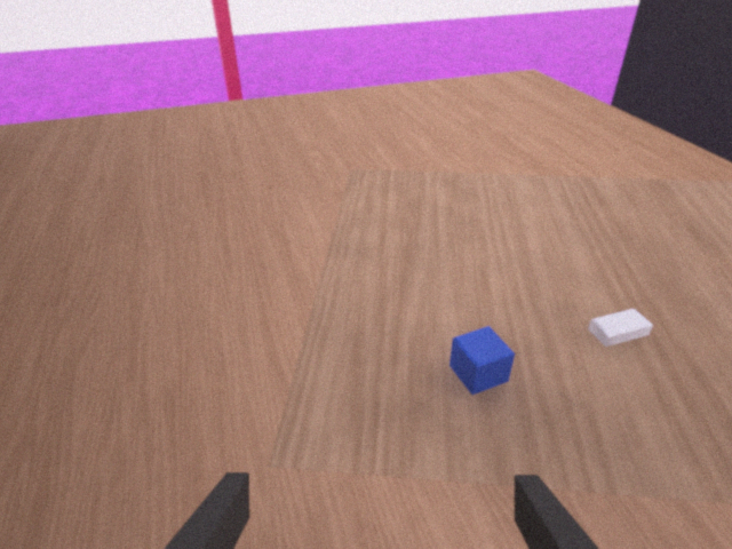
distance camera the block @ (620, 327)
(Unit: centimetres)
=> 35 cm.
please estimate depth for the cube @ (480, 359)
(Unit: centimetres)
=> 30 cm.
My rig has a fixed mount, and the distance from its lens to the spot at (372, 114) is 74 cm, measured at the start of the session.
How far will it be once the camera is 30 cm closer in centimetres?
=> 44 cm.
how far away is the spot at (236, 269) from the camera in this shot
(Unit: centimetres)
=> 44 cm.
